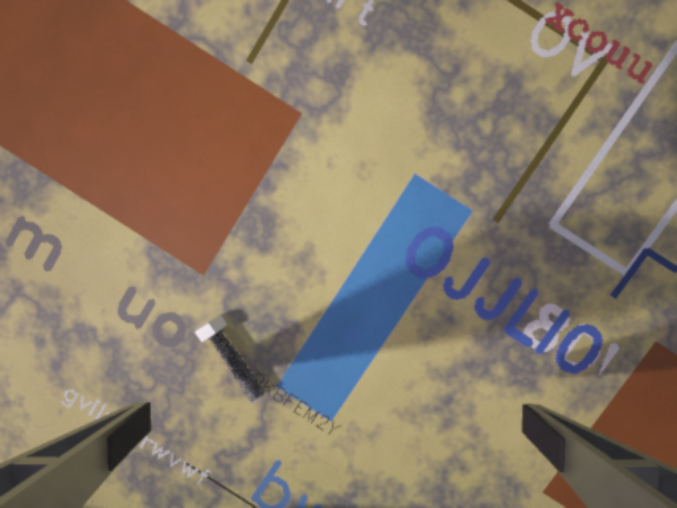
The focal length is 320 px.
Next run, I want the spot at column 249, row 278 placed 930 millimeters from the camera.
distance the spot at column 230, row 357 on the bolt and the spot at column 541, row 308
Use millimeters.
107

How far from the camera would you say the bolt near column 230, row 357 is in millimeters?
107

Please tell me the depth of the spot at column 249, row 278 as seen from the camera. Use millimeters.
112

